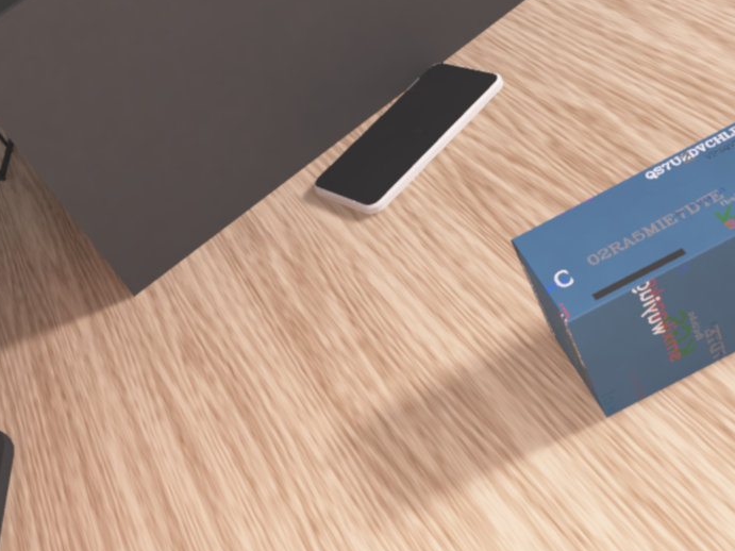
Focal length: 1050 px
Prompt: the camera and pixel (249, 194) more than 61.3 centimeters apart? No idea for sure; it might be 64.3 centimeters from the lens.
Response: Yes

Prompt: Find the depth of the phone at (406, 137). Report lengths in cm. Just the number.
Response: 74

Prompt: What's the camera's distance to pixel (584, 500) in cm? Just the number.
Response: 50

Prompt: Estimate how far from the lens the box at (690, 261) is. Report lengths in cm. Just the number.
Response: 47.6

